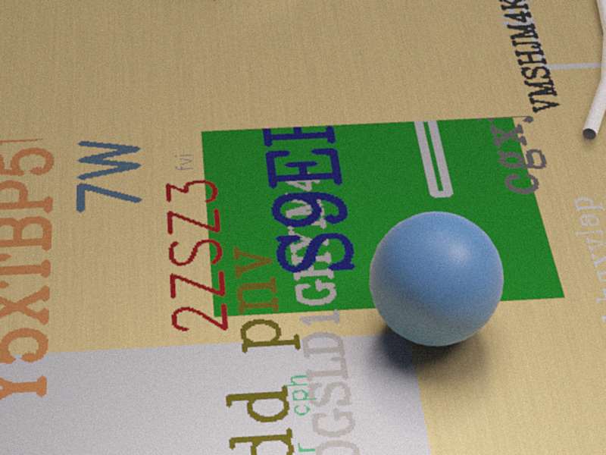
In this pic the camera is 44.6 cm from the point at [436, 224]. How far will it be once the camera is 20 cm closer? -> 24.6 cm
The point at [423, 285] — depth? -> 43.9 cm
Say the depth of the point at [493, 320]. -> 47.1 cm
